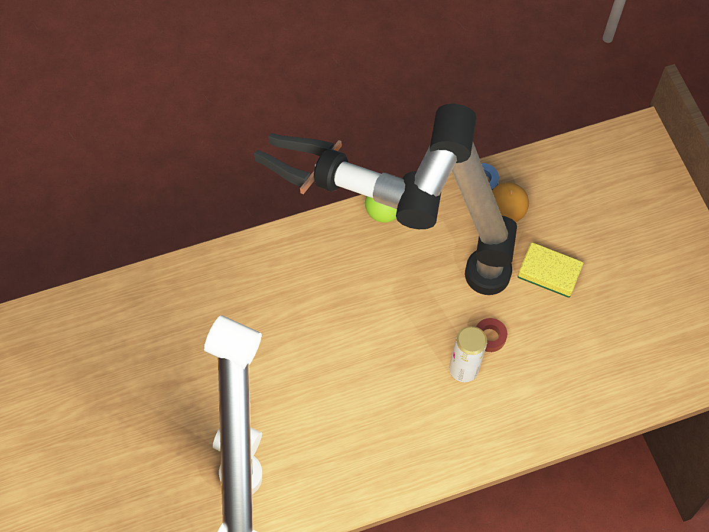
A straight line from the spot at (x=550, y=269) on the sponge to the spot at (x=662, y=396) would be 0.3 m long.
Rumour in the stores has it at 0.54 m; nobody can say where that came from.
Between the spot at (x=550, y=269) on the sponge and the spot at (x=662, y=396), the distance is 0.3 m.
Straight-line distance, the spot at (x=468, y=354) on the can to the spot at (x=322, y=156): 0.43 m.
